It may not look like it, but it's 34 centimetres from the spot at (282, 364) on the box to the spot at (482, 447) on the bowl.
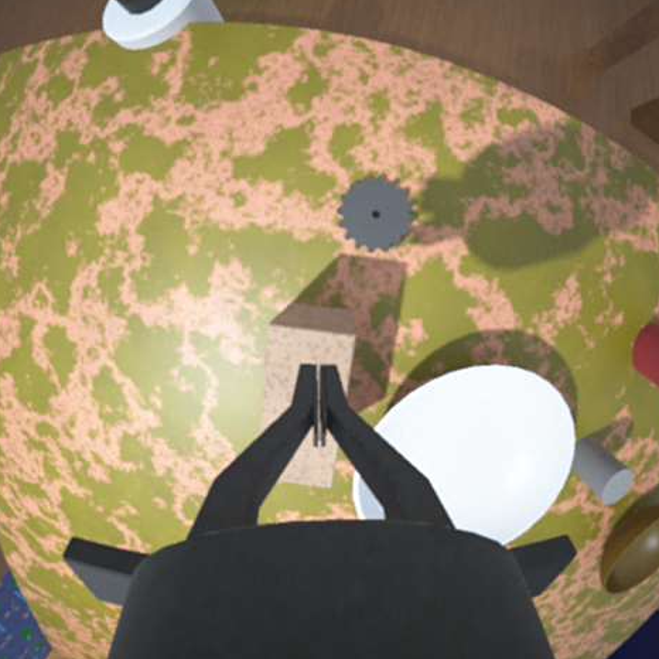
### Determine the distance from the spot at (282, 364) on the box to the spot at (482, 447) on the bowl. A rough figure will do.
34 centimetres

